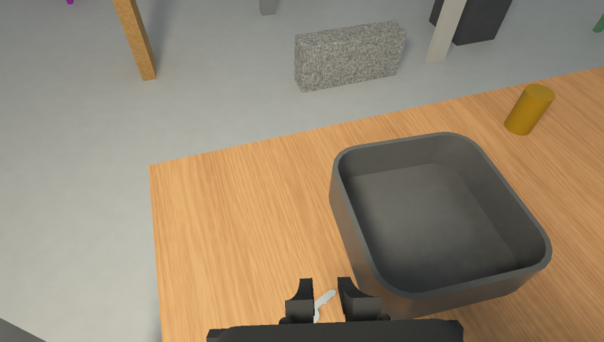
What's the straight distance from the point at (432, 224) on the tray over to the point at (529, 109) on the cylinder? It's about 183 mm.
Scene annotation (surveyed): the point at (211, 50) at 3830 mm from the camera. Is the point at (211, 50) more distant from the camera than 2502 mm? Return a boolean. True
